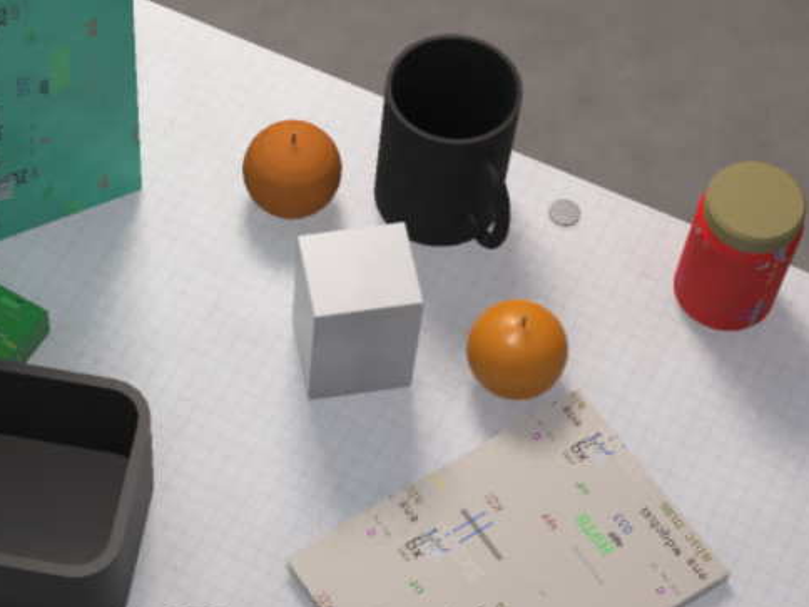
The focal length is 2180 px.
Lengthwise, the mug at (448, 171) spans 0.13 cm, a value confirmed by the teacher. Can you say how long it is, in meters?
About 0.13 meters, going by the photo. Is 0.13 cm a typo?
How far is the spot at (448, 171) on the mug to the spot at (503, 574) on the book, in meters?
0.25 meters
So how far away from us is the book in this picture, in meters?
1.27 meters
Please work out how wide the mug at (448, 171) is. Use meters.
0.08 meters
